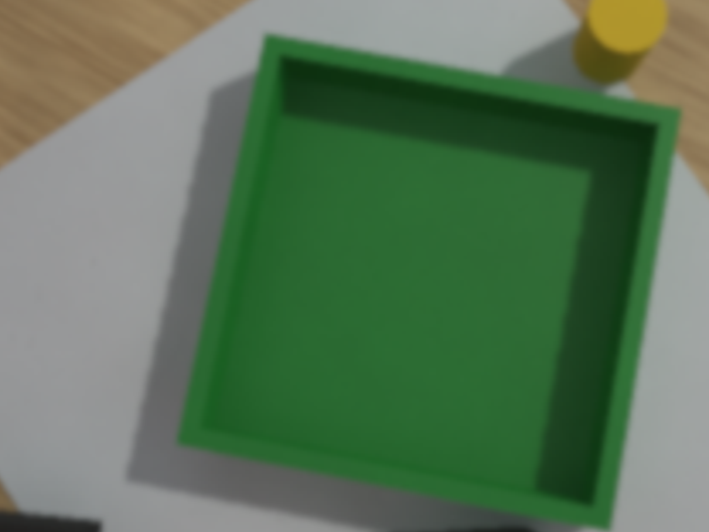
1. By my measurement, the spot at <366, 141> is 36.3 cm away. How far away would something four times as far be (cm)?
145.2 cm.
